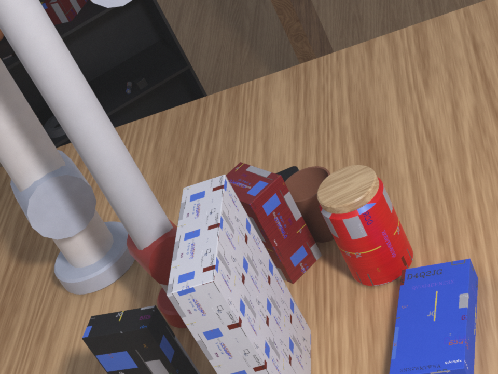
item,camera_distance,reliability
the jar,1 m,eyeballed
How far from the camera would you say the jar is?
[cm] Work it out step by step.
Real size ≈ 16.5 cm
Endpoints: (338, 169), (392, 280)
Size in the image = √((392 − 338)² + (280 − 169)²) = 123 px
Focal length ≈ 1050 px
Distance = focal length × real size ÷ size in the image = 1050 × 16.5 ÷ 123 = 140.9 cm
